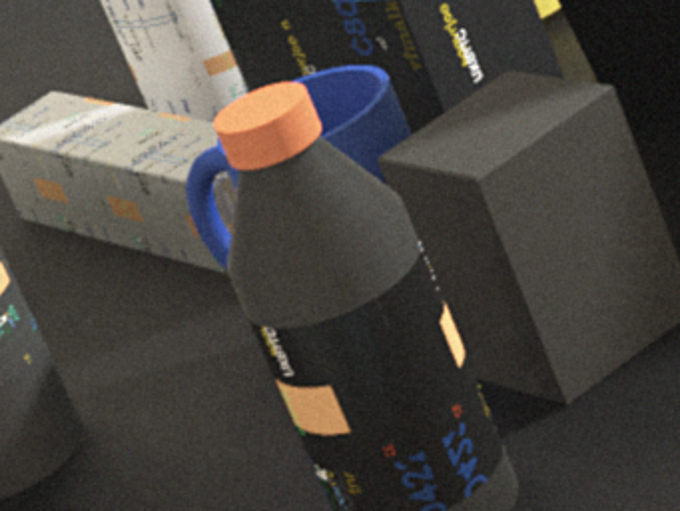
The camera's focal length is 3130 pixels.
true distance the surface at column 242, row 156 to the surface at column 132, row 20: 38.6 cm
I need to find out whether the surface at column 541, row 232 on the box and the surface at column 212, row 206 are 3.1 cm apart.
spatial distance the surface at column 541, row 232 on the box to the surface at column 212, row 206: 17.4 cm
